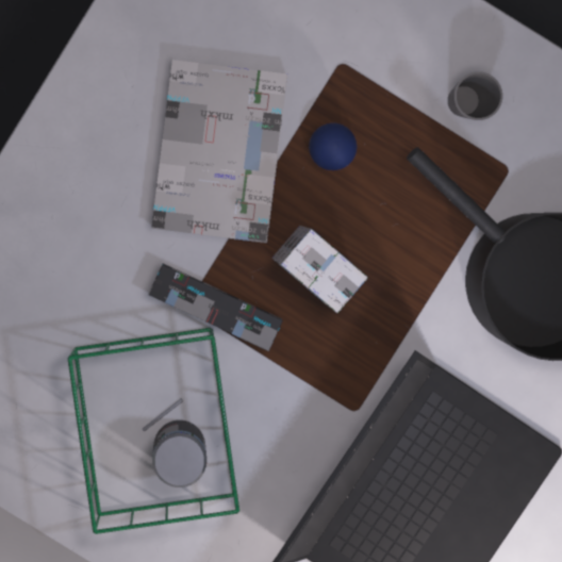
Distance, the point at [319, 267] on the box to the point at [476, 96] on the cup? Around 0.37 metres.
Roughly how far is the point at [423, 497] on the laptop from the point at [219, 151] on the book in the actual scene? Around 0.57 metres.
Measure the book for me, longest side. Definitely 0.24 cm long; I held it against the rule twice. About 0.24 metres, going by the photo. Is 0.24 cm a typo?
